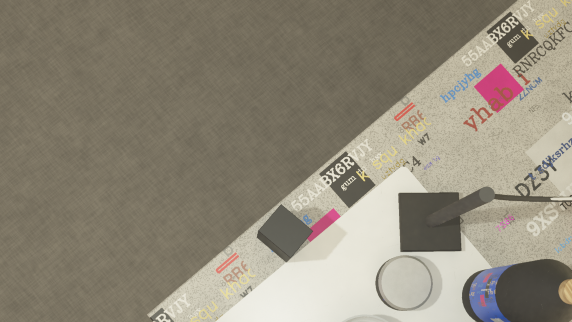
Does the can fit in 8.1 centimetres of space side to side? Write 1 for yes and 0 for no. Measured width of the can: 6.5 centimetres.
1
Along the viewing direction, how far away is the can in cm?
about 83.1 centimetres
